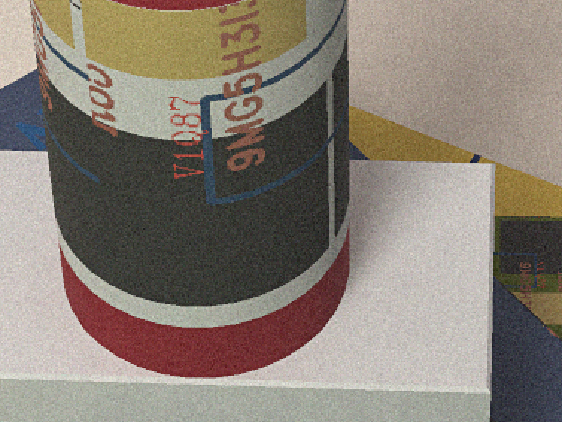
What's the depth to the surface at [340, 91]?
55.9 centimetres.
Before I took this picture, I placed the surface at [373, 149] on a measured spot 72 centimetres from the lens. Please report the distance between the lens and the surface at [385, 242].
60.7 centimetres.
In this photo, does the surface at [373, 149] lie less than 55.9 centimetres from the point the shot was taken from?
Nope.
